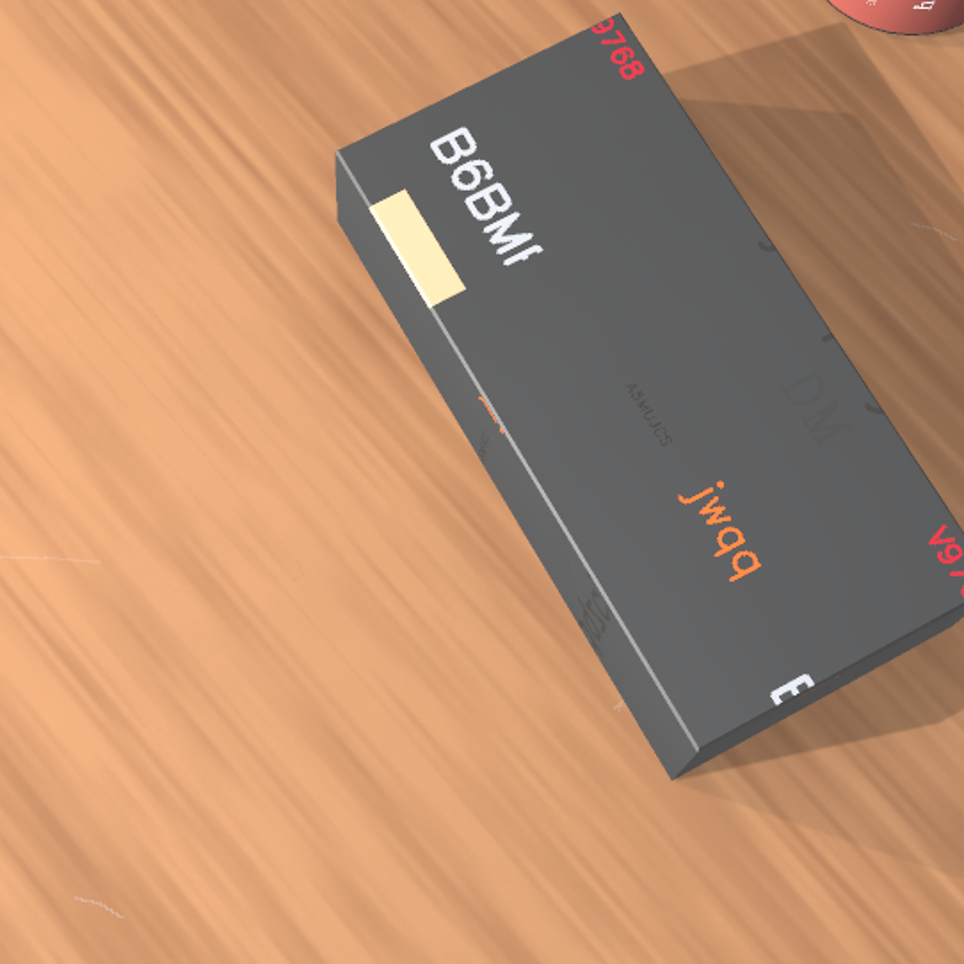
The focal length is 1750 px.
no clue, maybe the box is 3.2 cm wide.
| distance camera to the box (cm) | 46.6 |
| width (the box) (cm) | 9.8 |
